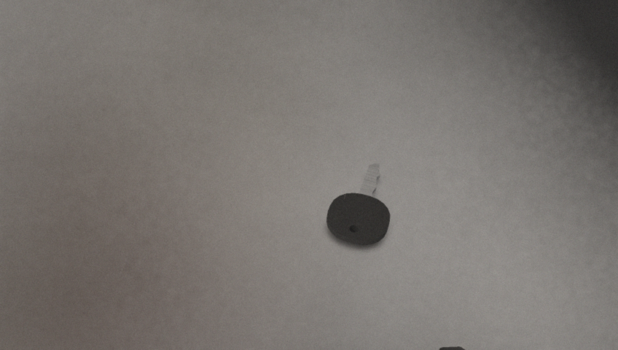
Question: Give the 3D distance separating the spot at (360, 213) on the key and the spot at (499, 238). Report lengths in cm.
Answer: ~6.1 cm

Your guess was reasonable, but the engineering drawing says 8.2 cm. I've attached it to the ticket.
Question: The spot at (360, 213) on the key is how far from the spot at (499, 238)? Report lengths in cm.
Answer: 8.2 cm

